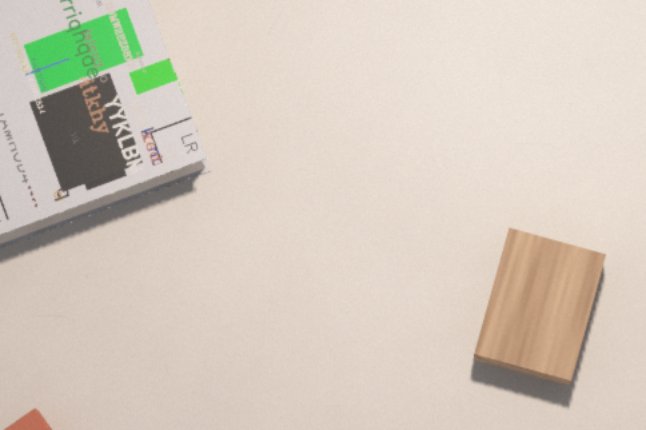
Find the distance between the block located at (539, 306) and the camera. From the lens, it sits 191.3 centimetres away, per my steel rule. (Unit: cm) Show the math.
Depth ≈ 191.3 cm (your figure)
No estimate is needed, so the answer is 191.3 cm.
